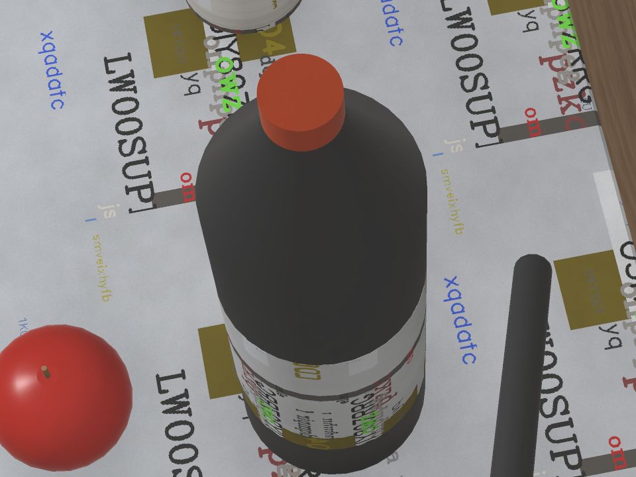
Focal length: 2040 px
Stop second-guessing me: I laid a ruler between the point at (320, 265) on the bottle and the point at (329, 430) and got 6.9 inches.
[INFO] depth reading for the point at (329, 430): 35.4 inches
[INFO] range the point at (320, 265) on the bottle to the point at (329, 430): 6.9 inches
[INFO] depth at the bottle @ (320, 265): 29.2 inches
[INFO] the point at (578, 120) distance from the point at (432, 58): 3.2 inches
